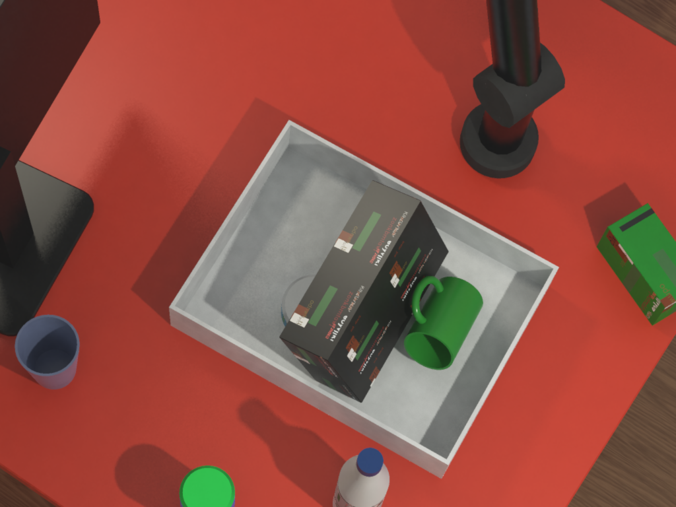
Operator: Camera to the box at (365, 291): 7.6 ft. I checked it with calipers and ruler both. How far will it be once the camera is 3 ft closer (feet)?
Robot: 4.6 ft
